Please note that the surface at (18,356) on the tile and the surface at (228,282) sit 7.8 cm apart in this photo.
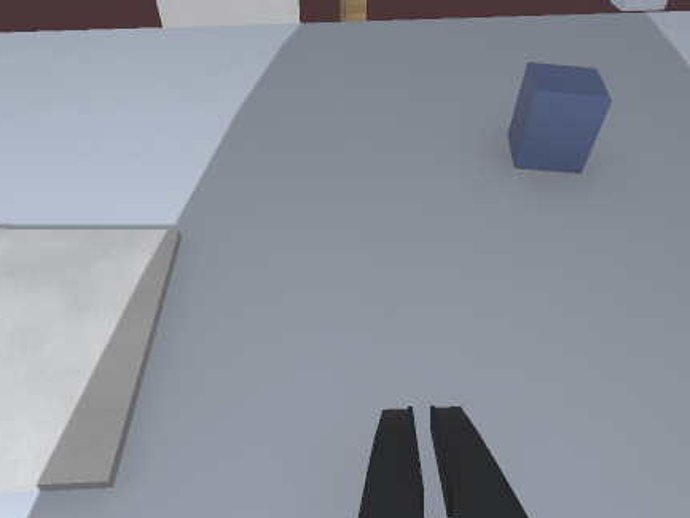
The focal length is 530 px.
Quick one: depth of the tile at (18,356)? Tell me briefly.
The depth is 20.3 cm.
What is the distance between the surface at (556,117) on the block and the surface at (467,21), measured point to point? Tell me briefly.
I get 20 cm.
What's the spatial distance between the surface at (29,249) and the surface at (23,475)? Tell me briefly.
10.2 cm
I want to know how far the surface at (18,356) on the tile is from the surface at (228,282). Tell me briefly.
Straight line: 7.8 cm.
